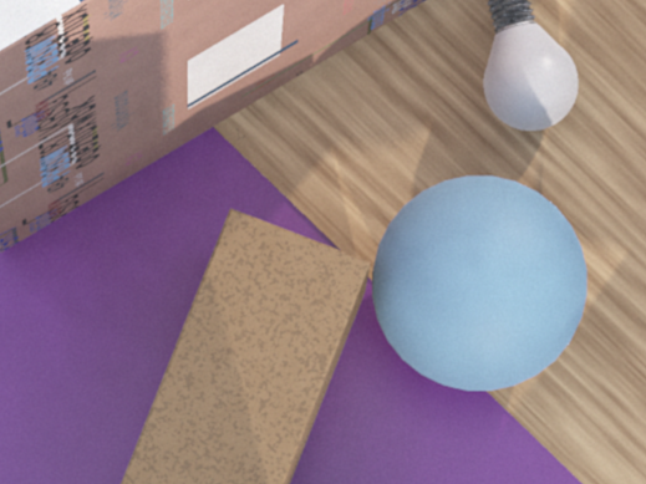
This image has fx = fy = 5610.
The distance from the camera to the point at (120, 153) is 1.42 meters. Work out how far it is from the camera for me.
1.42 meters.
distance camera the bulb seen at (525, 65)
1.44 meters.
